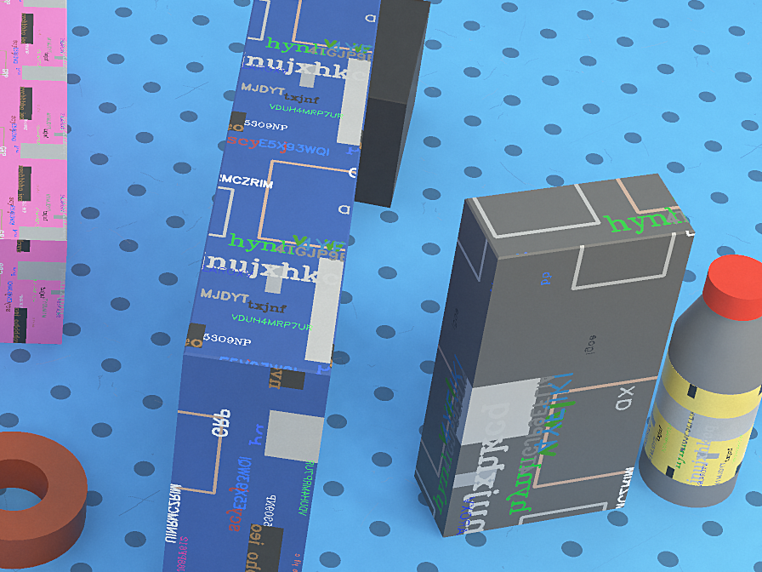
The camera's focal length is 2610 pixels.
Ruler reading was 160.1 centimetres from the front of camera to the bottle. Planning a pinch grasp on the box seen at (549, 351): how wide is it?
13.6 centimetres wide.

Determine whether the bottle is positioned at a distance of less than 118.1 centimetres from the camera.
no

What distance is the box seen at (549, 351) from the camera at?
The camera is 154.1 centimetres from the box seen at (549, 351).

